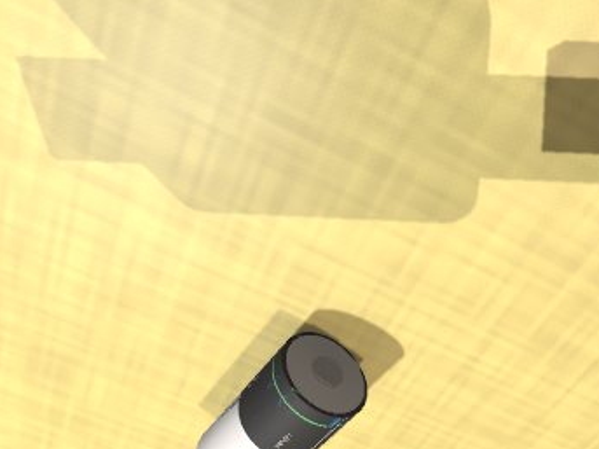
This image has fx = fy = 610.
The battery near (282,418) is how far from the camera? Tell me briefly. Depth: 0.187 m.
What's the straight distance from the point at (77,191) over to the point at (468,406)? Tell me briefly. Roughly 0.148 m.
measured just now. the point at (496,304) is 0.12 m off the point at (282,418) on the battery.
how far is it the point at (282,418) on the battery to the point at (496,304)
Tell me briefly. According to the information above, 0.12 m.
